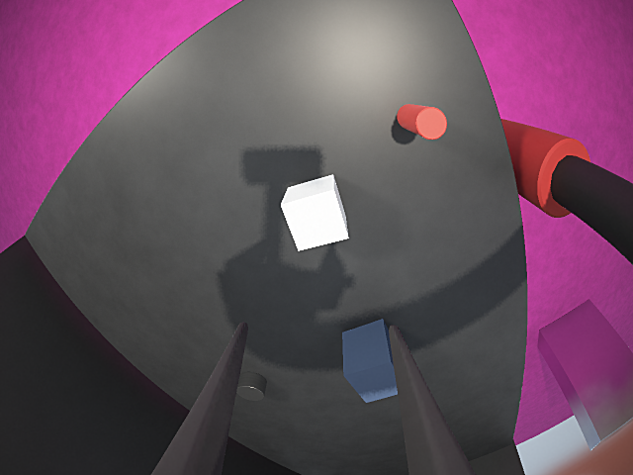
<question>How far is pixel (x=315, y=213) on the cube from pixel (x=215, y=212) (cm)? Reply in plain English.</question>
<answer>Around 11.3 cm, point to point.</answer>
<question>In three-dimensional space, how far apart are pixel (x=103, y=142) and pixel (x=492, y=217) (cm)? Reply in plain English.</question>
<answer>Estimated: 42.5 cm.</answer>
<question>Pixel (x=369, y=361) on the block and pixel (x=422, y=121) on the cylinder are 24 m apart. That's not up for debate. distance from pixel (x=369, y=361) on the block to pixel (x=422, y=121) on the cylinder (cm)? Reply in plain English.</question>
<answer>That 24 m doesn't fit this picture. I'd estimate 24.1 cm.</answer>
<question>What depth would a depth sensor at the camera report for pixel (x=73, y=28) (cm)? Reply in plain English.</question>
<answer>It's about 67.9 cm away.</answer>
